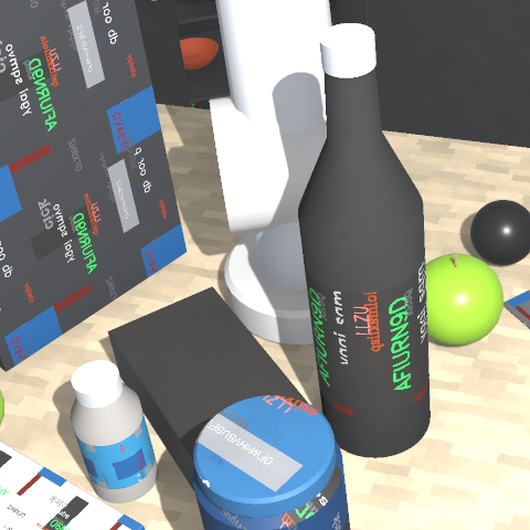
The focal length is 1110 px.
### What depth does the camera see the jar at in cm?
Its depth is about 58.7 centimeters.

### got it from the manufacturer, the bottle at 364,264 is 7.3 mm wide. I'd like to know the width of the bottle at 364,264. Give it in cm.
About 7.3 centimeters, going by the photo. Is 7.3 mm a typo?

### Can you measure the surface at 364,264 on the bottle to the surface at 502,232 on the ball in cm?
They're about 24.9 centimeters apart.

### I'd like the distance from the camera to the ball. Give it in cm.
The camera is 86.9 centimeters from the ball.

